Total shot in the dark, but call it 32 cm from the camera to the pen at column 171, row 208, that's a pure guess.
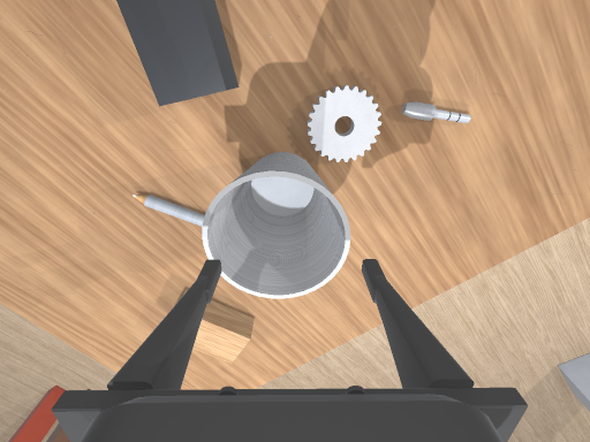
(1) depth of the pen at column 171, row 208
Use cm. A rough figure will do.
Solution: Along the camera's viewing axis, the pen at column 171, row 208 is 25 cm out.
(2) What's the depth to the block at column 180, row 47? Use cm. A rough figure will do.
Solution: Seen from the camera, the block at column 180, row 47 lies at a depth of 16 cm.
